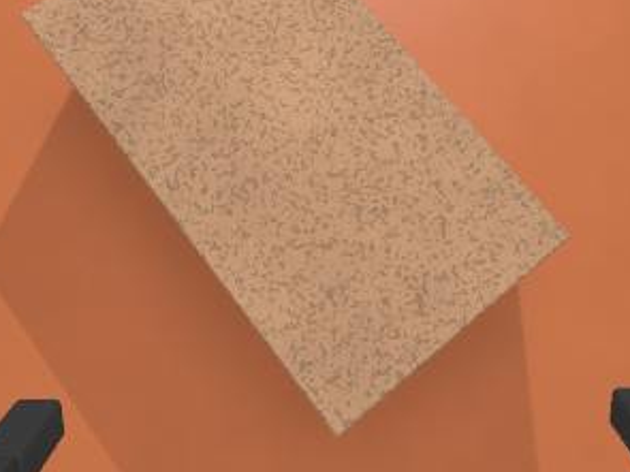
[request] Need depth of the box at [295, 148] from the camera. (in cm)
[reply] 26.5cm
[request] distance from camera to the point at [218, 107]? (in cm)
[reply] 26.8cm
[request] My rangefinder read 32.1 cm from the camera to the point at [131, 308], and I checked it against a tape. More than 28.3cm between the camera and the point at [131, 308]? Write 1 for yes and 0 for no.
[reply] 1
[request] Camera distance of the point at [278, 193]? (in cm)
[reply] 26.1cm
